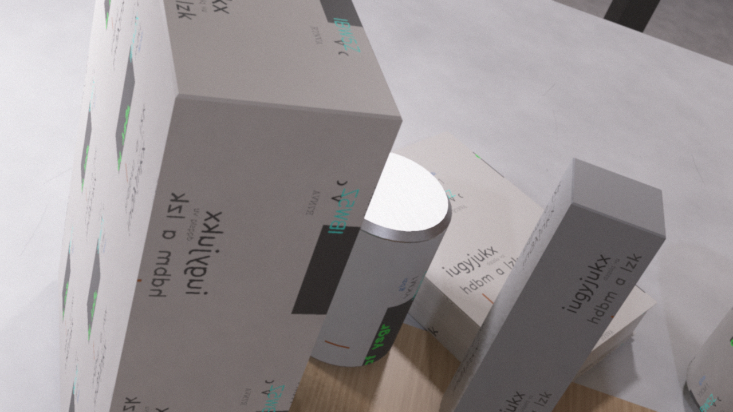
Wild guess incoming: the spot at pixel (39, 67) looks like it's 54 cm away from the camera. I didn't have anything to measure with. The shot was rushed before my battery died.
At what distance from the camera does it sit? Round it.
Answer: roughly 70 cm
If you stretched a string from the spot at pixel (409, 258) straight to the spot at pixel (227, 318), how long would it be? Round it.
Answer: roughly 22 cm
